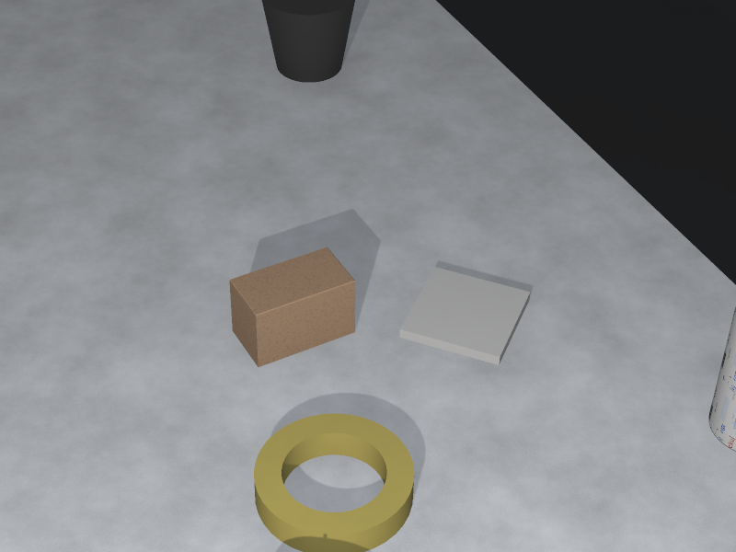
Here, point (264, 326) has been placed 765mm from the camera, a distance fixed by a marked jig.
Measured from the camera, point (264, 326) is 765mm away.
